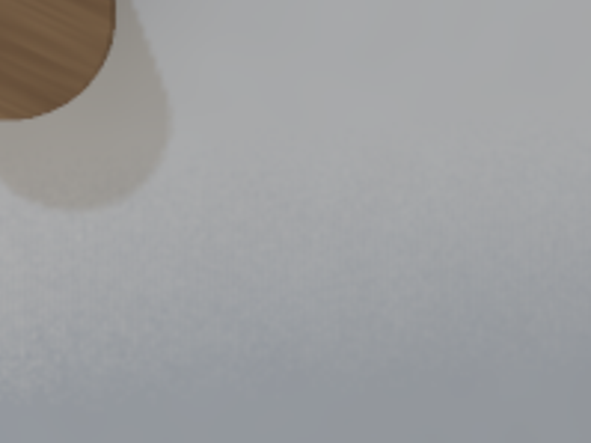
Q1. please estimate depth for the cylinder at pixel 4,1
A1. around 22.2 centimeters

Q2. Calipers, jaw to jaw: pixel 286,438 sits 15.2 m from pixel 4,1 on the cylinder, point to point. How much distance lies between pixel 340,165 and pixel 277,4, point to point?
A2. around 4.4 centimeters

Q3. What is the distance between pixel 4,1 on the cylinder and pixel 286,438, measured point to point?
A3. That 15.2 m doesn't fit this picture. I'd estimate 15.2 centimeters.

